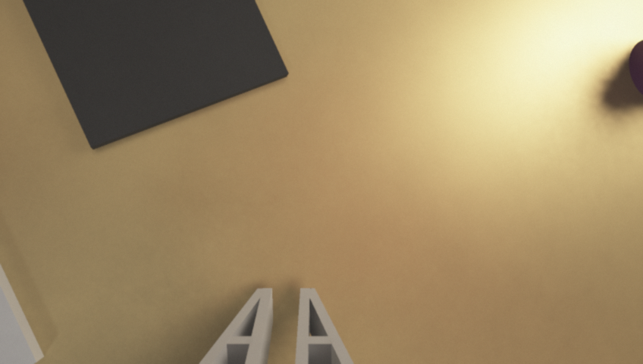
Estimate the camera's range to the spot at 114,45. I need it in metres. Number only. 0.154
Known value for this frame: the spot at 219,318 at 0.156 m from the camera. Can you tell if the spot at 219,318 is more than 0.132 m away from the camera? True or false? True.
